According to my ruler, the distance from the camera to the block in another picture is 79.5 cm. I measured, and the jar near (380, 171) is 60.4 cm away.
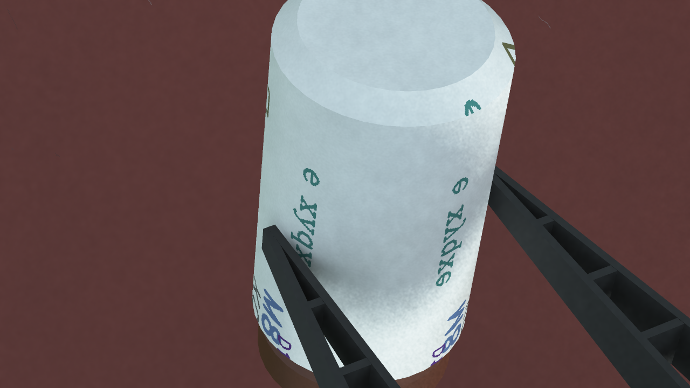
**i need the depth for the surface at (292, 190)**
About 62.9 cm.

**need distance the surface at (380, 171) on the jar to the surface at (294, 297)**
About 5.6 cm.

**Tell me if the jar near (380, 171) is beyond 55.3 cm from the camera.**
Yes.

